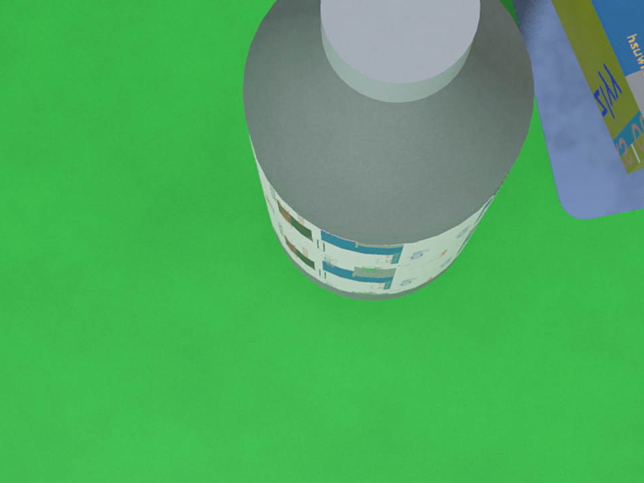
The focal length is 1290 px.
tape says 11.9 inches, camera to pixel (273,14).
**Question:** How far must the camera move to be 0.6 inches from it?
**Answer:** That comes to 11.3 inches.

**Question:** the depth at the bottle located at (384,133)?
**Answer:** The camera is 10.7 inches from the bottle located at (384,133).

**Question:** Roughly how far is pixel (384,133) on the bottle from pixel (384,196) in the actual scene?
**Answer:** Straight line: 0.8 inches.

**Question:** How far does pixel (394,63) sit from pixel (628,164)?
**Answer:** I get 7.7 inches.

